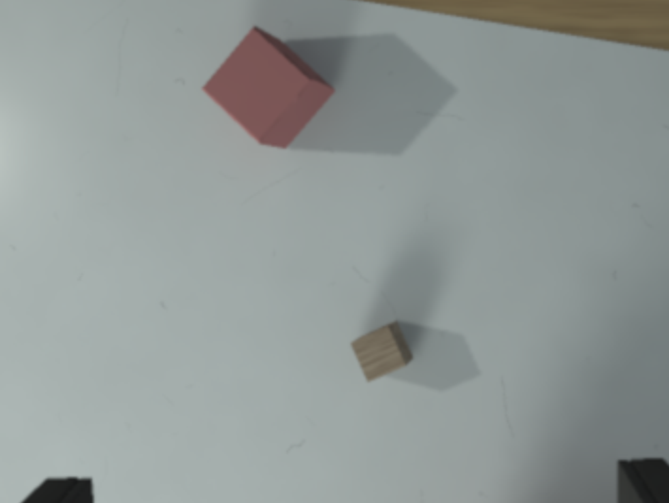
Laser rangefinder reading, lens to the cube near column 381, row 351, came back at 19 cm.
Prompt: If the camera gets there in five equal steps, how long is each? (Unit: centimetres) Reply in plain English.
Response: That would be 3.8 cm.

